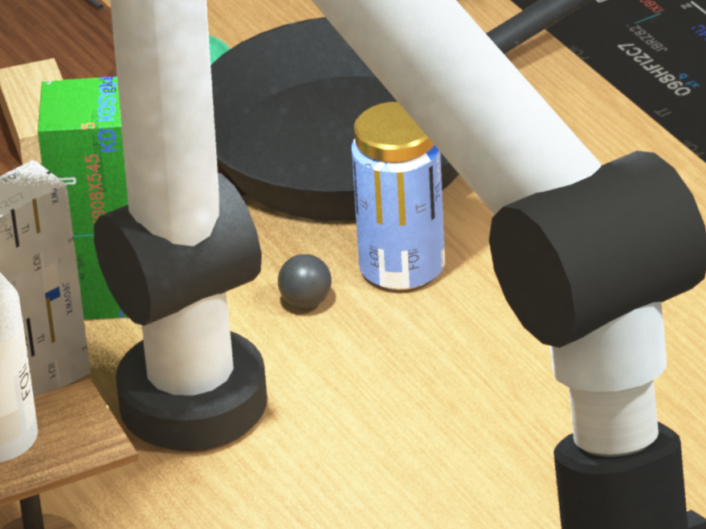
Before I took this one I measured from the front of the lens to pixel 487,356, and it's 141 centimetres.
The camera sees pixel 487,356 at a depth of 141 centimetres.
